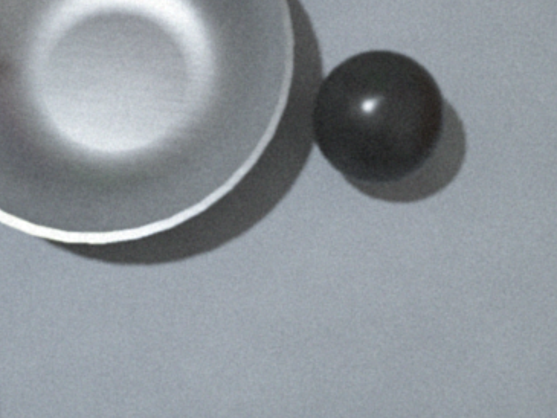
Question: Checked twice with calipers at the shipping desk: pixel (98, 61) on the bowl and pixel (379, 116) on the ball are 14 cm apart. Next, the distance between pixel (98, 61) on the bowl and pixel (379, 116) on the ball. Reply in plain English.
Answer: Straight line: 14 cm.

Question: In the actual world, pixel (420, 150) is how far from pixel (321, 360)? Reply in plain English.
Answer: 10.2 cm

